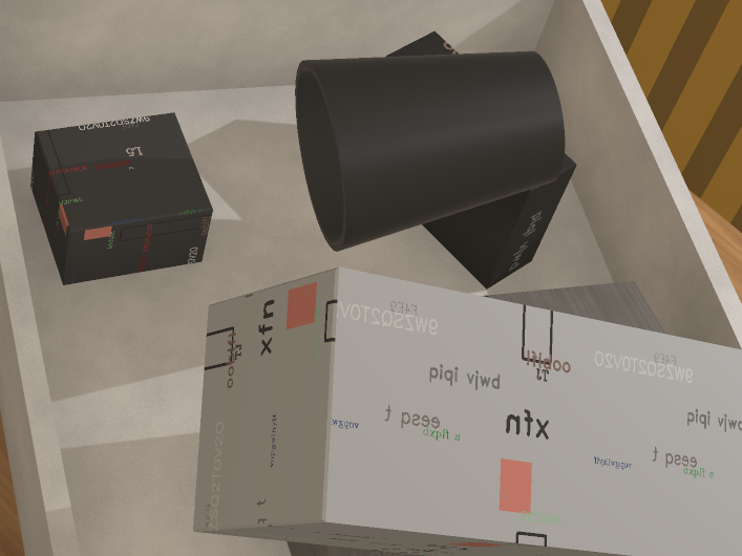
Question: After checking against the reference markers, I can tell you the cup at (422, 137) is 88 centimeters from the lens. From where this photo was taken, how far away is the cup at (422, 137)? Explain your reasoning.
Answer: Distance from the camera ≈ 88.0 cm (from the question)
So the depth is 88.0 cm.
